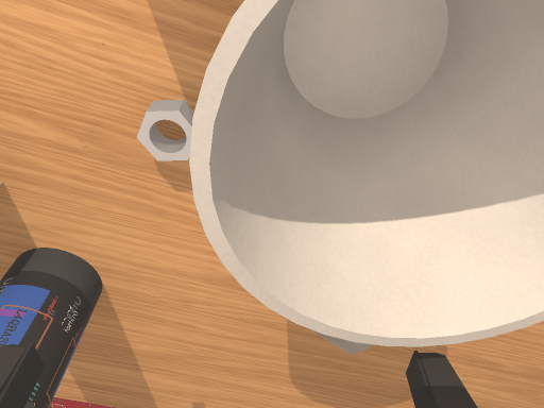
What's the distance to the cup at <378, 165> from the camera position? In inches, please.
4.9 inches

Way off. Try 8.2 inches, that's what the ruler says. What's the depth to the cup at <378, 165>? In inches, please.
8.2 inches

